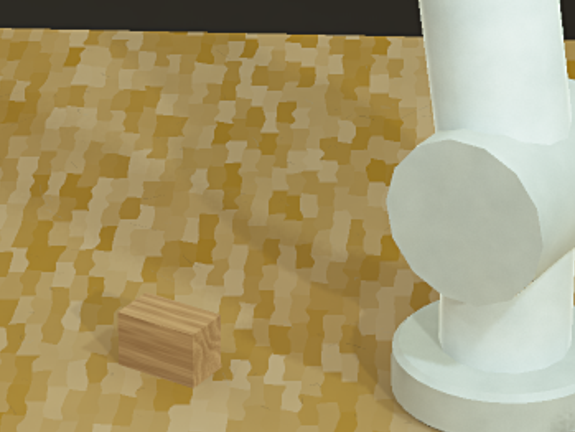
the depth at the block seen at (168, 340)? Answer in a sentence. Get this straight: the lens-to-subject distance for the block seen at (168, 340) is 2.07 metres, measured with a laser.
The camera sees the block seen at (168, 340) at a depth of 2.07 metres.
